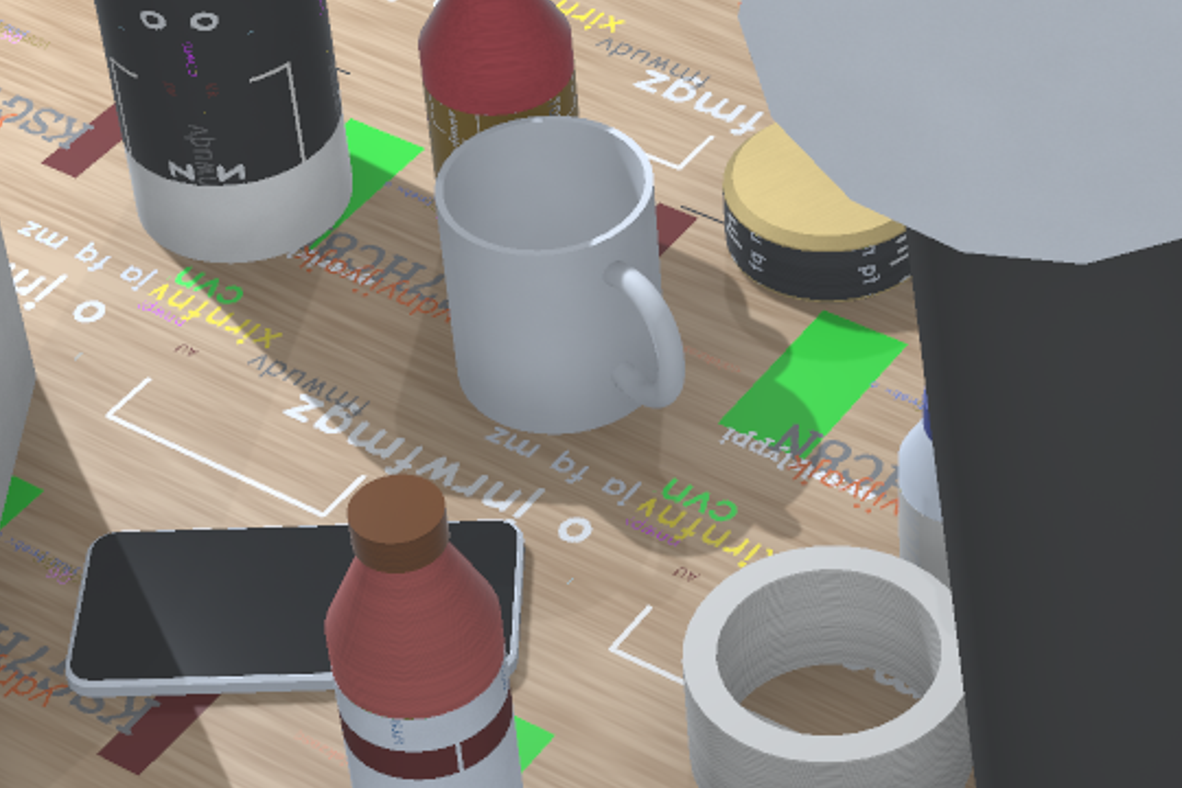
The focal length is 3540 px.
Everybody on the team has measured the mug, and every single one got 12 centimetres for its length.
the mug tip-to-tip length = 12 centimetres
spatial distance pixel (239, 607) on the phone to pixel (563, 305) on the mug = 16.1 centimetres
